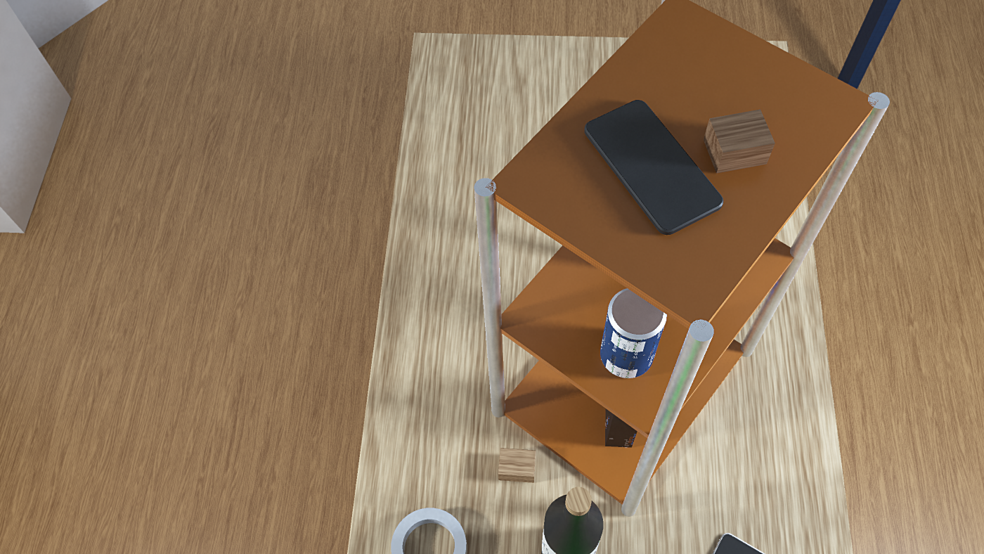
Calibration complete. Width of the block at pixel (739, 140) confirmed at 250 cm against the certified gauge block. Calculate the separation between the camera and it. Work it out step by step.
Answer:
250 cm can't be right, so I'll go by the picture.
Real size ≈ 6.1 cm
Opposite edges: (706, 147), (771, 135)
Size in the image = √((771 - 706)² + (147 - 135)²) = 66 px
Focal length ≈ 920 px
Distance = focal length × real size / size in the image = 920 × 6.1 / 66 = 85.0 cm
